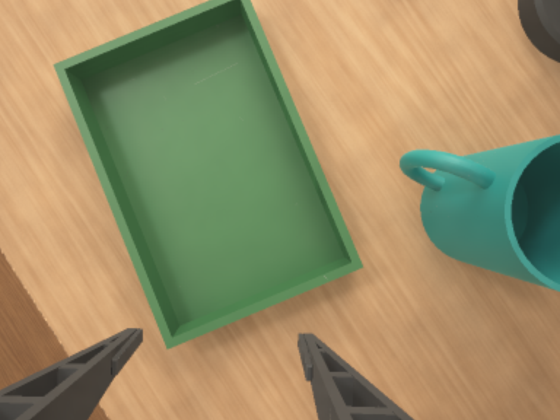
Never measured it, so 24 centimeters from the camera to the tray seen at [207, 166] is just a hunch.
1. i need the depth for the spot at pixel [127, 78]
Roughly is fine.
approximately 28 centimeters
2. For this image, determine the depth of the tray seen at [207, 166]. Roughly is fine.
approximately 28 centimeters
